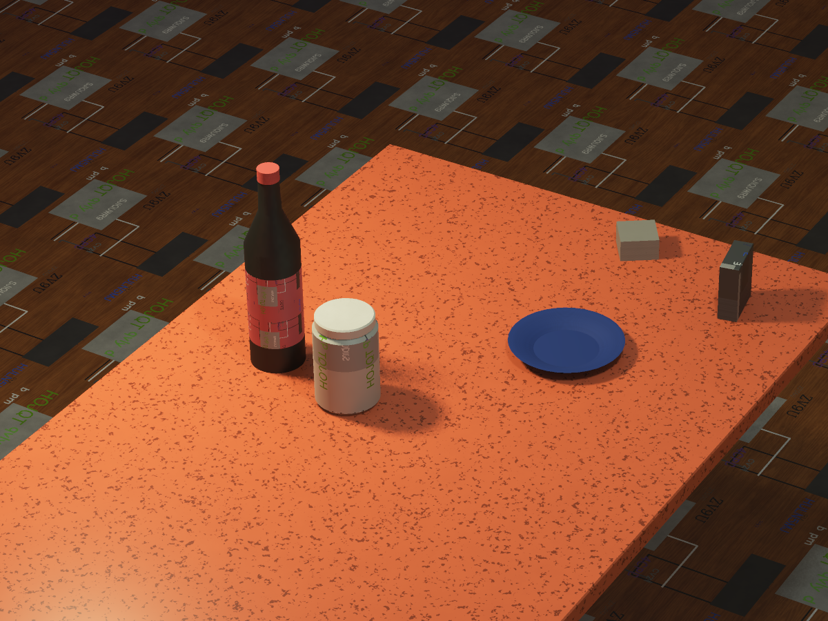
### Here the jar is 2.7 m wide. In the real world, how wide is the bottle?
0.07 m

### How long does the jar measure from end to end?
0.15 m

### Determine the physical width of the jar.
About 0.09 m, going by the photo. Is 2.7 m a typo?

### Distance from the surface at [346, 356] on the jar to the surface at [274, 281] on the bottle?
0.15 m

